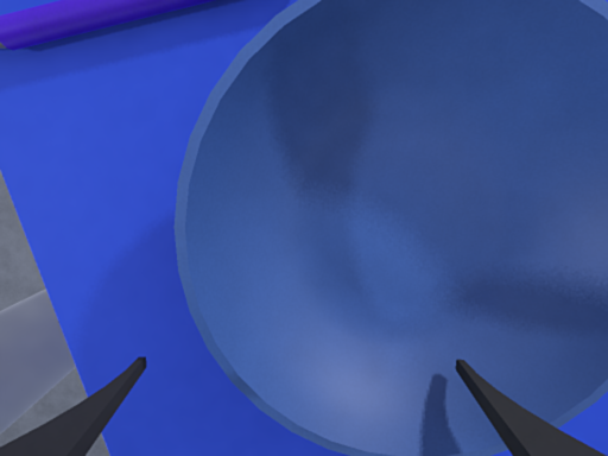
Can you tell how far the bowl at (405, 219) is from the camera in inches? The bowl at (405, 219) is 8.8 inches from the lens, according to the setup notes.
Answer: 8.8 inches
